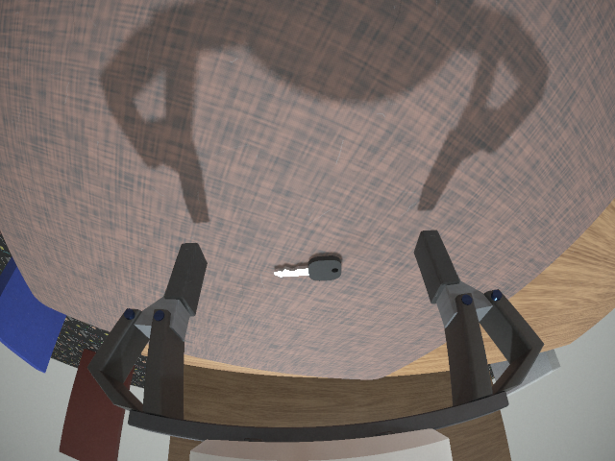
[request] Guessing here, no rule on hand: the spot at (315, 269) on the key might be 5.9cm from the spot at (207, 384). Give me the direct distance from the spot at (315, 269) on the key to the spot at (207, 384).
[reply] 52.7cm.
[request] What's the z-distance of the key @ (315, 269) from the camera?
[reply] 15.7cm.
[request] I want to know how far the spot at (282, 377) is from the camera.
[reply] 57.7cm.
